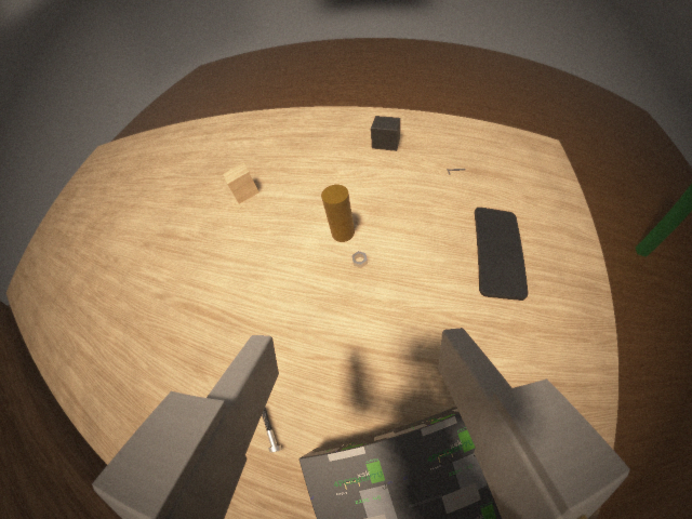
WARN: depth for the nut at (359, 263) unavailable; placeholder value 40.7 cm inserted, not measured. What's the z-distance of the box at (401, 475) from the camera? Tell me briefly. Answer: Looks like 17.4 cm.
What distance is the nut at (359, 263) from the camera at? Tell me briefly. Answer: 35.8 cm or so.
